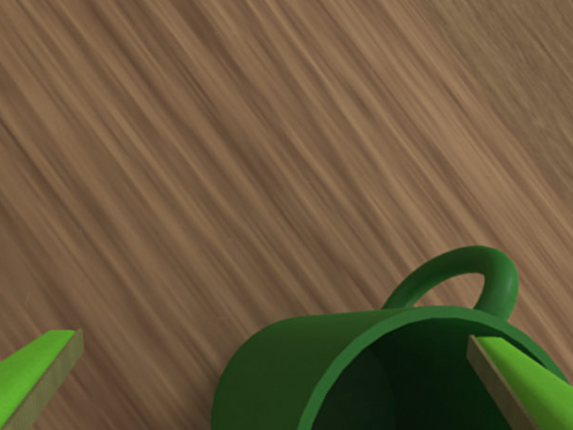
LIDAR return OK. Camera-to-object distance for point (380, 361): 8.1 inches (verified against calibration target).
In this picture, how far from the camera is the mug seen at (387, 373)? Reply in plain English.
The mug seen at (387, 373) sits 8.1 inches from the camera.
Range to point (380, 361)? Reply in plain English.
The depth of point (380, 361) is 8.1 inches.
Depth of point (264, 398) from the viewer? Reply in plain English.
Along the camera's viewing axis, point (264, 398) is 5.1 inches out.
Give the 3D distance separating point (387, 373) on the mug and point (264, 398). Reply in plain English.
The direct distance between point (387, 373) on the mug and point (264, 398) works out to 3.5 inches.
